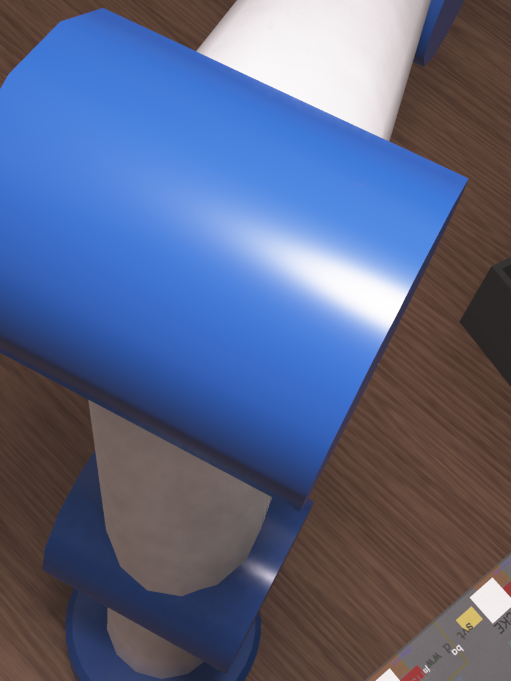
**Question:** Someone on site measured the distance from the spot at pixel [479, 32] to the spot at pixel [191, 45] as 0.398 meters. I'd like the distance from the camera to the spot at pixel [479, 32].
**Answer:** 1.323 meters

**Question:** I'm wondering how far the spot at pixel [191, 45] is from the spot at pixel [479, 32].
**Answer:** 0.398 meters

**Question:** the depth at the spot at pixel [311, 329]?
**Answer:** 0.27 meters

